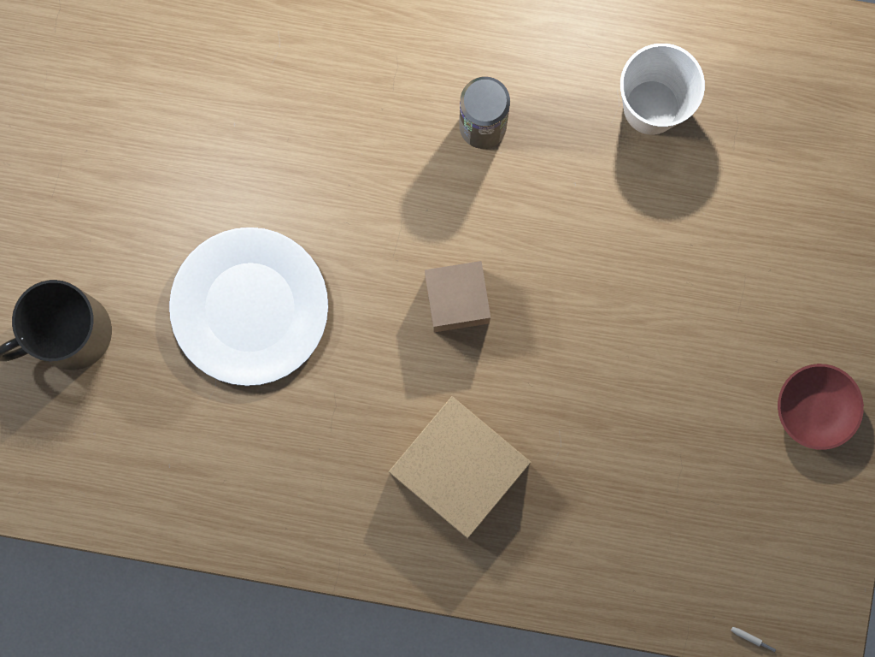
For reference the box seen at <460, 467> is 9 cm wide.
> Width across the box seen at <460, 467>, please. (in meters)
0.09 m
